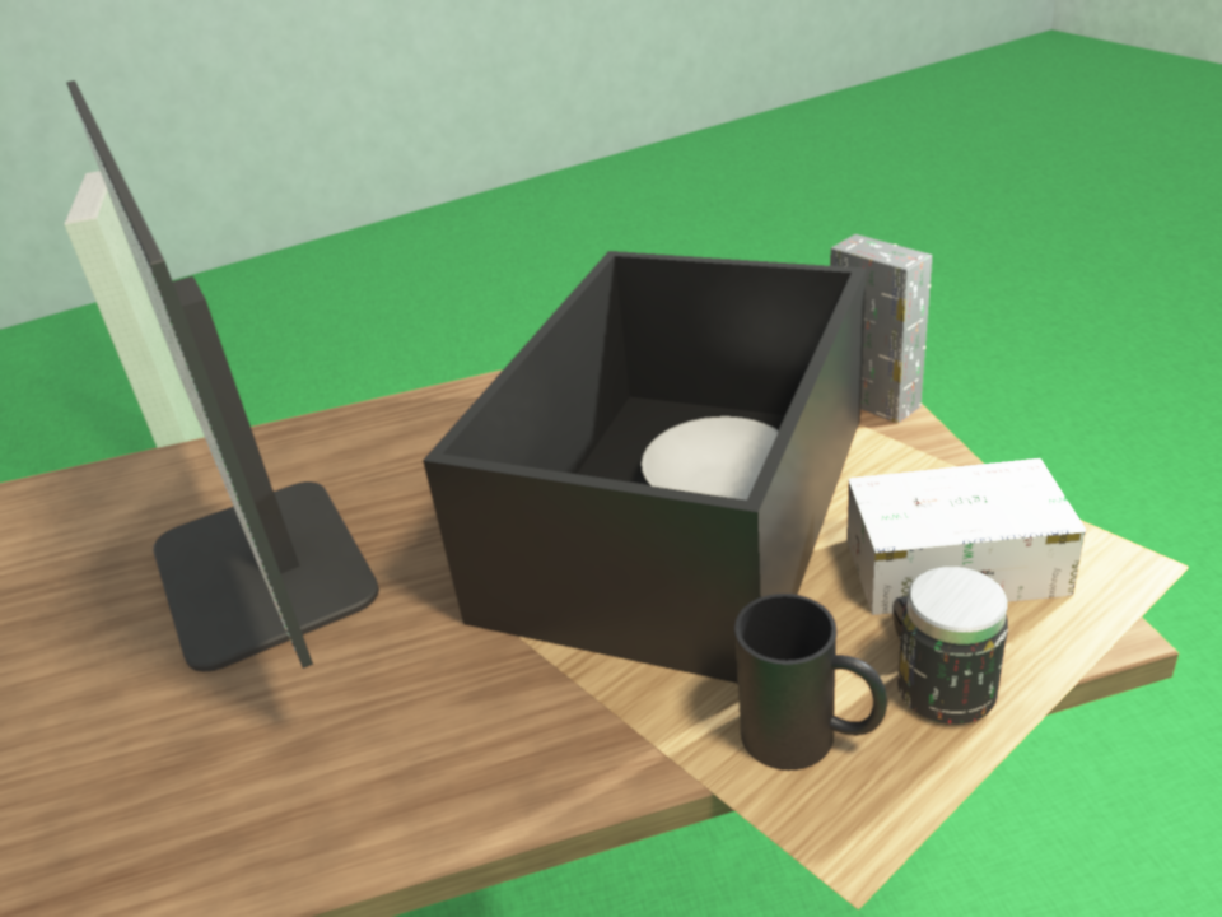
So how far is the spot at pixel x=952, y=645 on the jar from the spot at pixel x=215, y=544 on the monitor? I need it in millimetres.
It comes to 676 mm.
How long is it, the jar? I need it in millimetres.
around 109 mm
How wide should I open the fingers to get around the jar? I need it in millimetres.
Close to 69 mm.
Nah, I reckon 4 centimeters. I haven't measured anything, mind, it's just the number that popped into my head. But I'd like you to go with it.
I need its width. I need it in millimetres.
Maybe 69 mm.
